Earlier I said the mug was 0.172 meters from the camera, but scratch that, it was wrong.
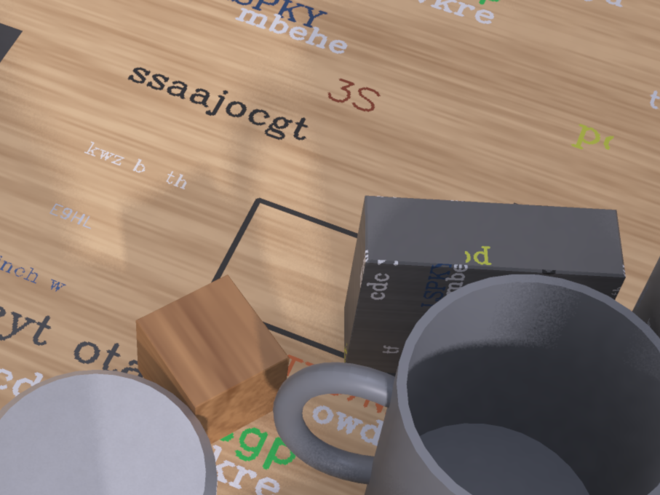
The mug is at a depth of 0.511 meters.
